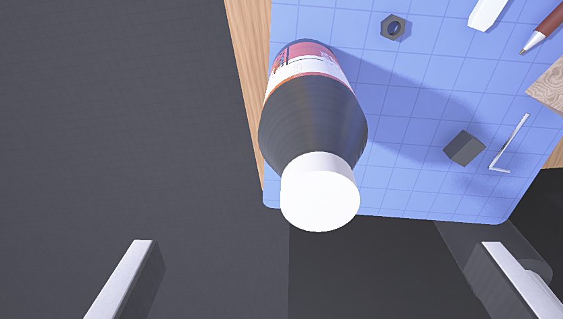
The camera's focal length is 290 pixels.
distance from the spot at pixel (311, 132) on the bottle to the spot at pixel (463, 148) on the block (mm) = 209
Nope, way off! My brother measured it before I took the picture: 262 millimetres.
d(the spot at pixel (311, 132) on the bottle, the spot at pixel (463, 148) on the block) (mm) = 262
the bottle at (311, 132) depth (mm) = 155
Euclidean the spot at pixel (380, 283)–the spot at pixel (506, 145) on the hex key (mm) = 504
